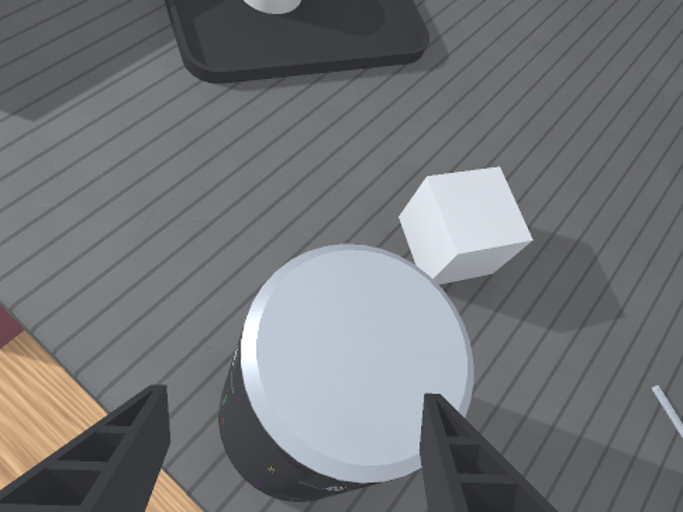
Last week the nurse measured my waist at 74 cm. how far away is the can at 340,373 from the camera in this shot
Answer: About 17.5 cm.
